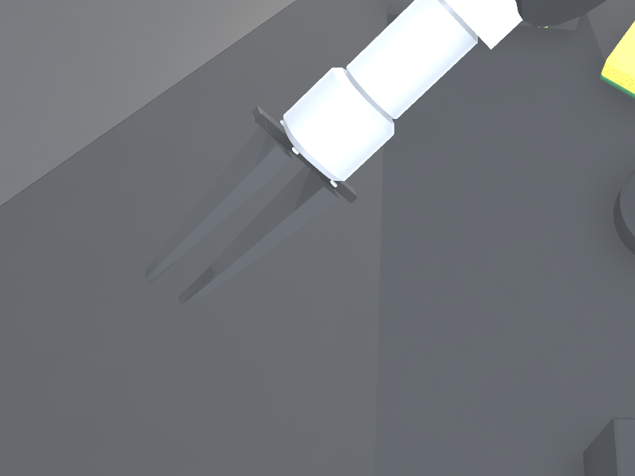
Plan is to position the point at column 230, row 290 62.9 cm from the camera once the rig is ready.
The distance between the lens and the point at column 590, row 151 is 108.1 cm.
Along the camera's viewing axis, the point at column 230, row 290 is 102.9 cm out.
